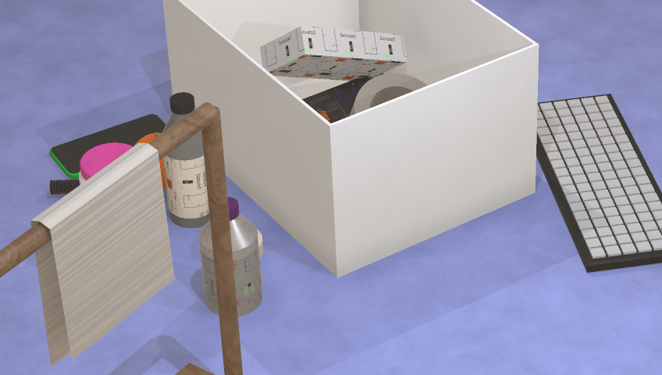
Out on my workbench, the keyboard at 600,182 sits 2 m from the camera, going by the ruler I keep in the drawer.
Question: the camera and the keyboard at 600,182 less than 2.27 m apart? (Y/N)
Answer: Y

